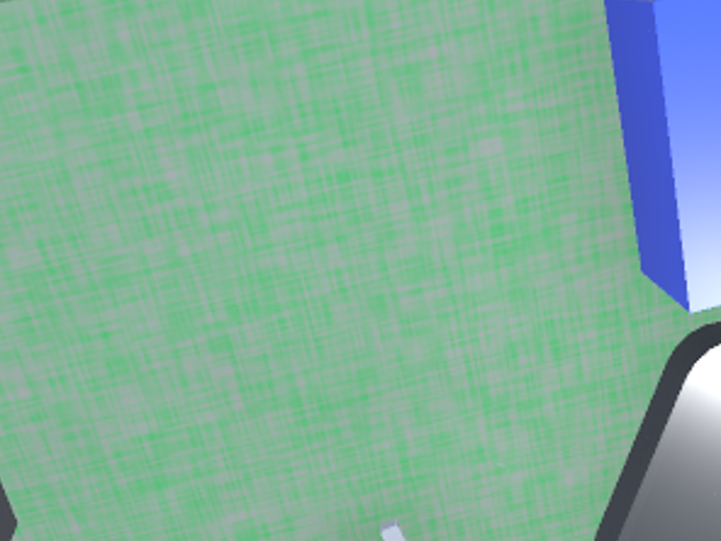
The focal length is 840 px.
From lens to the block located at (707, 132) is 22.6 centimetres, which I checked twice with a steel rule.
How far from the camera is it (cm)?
22.6
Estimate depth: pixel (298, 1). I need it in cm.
23.7
